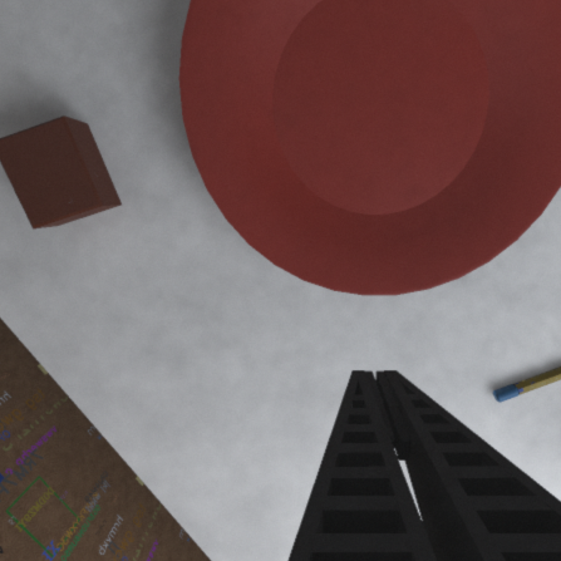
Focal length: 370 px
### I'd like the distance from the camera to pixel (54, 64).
21.8 cm from the camera.

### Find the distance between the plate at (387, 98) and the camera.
That's 20.5 cm.

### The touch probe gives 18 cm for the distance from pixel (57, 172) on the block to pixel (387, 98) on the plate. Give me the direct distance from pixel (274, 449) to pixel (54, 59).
It comes to 27.2 cm.

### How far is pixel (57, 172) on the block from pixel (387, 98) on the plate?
It comes to 18 cm.

